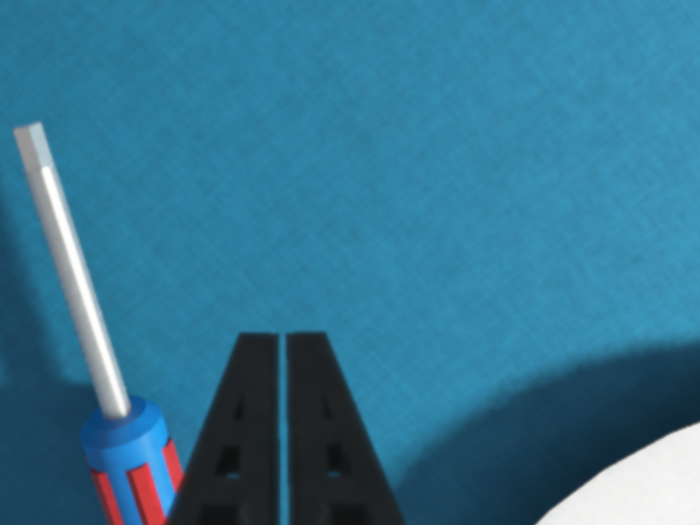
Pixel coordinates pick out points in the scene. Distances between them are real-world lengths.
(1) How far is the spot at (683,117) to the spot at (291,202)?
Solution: 9.4 centimeters.
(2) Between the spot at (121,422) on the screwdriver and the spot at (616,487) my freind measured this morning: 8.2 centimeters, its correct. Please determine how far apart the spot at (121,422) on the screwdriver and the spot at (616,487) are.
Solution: 8.2 centimeters.
